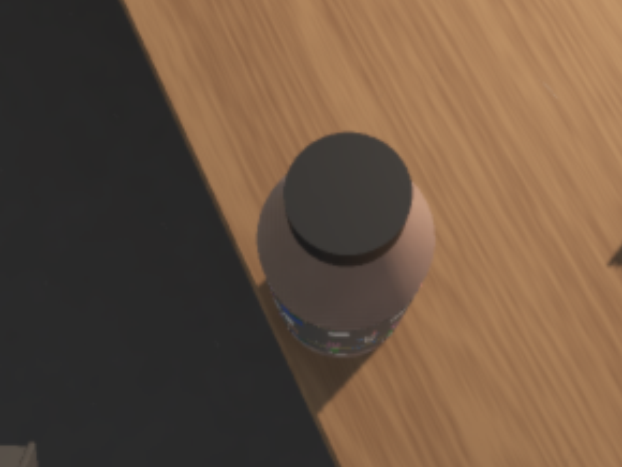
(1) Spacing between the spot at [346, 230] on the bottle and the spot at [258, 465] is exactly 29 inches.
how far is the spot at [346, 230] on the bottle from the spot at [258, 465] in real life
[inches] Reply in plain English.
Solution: Measured in 3D, the distance from the spot at [346, 230] on the bottle to the spot at [258, 465] is 29 inches.
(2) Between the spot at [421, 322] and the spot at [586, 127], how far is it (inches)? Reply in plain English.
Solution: The direct distance between the spot at [586, 127] and the spot at [421, 322] works out to 3.5 inches.
